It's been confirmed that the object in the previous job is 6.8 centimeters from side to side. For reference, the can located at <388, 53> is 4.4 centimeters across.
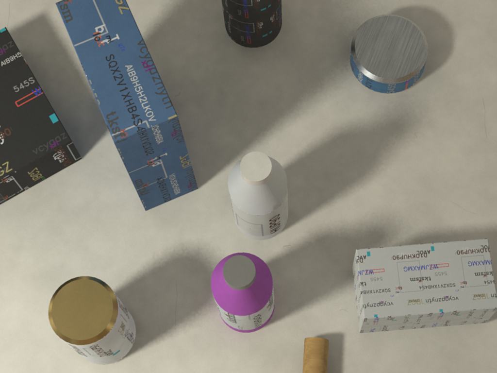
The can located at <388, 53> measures 4.4 centimeters across.
